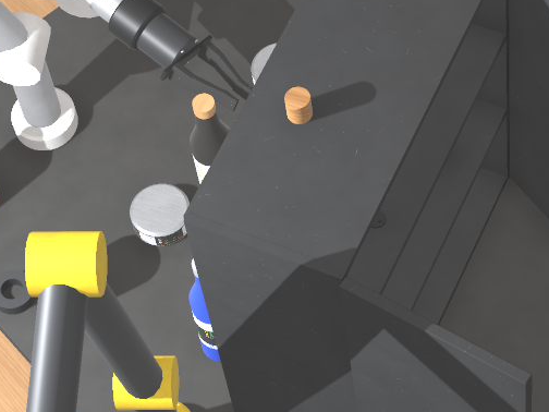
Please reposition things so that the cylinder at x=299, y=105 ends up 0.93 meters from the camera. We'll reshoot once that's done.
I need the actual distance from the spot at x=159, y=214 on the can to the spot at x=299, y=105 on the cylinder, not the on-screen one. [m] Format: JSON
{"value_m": 0.62}

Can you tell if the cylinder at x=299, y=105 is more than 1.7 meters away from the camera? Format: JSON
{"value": true}

